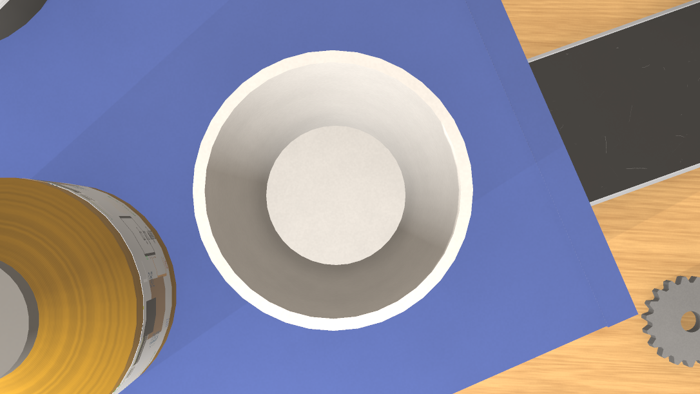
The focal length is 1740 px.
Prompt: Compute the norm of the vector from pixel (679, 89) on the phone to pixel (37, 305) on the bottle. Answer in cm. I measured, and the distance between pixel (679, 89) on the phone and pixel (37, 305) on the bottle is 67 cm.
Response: 67 cm

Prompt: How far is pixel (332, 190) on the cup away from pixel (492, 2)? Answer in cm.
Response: 10.8 cm

